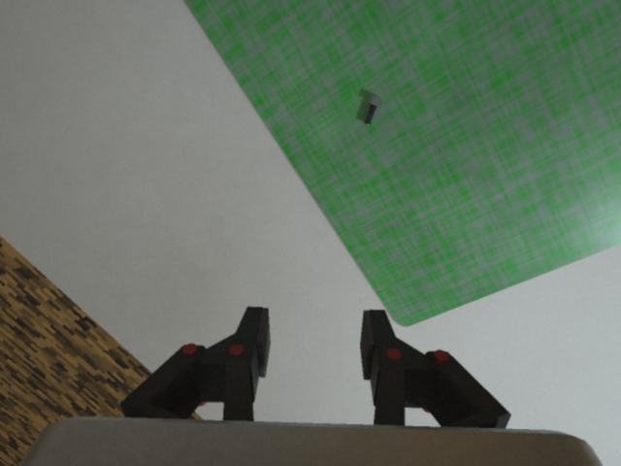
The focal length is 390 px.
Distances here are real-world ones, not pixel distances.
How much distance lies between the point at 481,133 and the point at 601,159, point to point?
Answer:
9.7 cm
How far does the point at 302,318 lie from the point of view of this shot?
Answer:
43.6 cm
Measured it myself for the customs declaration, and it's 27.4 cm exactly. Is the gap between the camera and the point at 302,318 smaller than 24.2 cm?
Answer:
no
